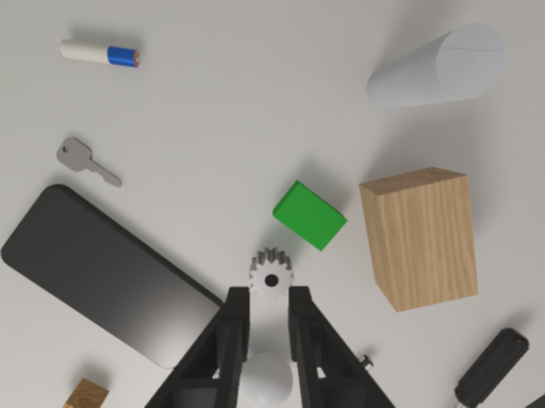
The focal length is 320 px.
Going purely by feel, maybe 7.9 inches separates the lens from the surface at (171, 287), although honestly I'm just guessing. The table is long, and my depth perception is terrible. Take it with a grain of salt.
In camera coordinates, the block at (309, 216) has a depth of 8.4 inches.
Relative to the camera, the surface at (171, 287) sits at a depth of 9.1 inches.
